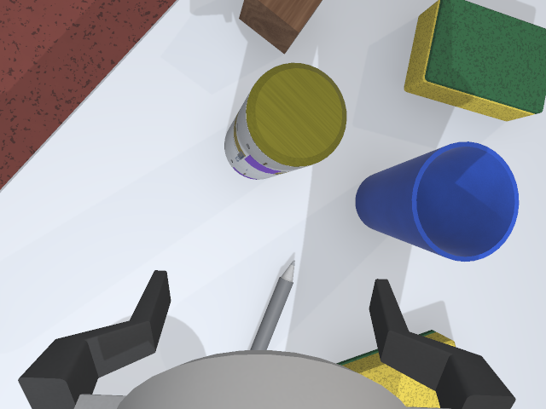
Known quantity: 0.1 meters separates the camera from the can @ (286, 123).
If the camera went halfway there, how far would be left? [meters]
0.05 meters
